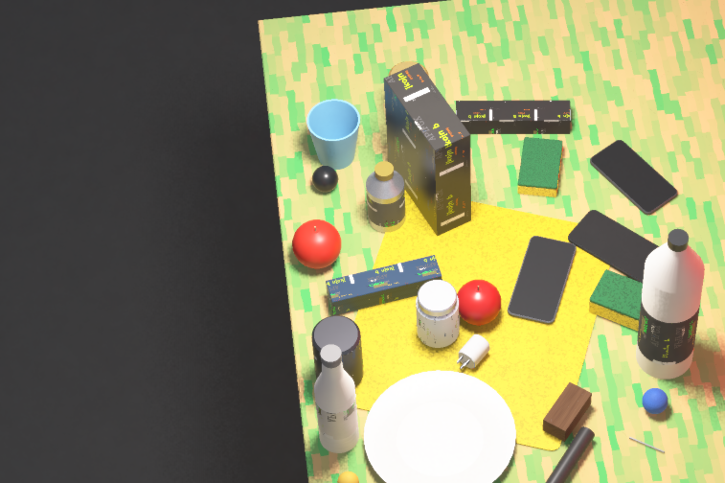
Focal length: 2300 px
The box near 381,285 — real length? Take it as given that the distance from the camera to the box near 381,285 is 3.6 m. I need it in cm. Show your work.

Depth: about 360.0 cm (given)
Opposite edges: (329, 298), (439, 271)
Size in the image = sqrt((439 - 329)^2 + (298 - 271)^2) = 113 px
Actual size = depth * size in the image / focal length = 360.0 * 113 / 2300 = 17.7 cm
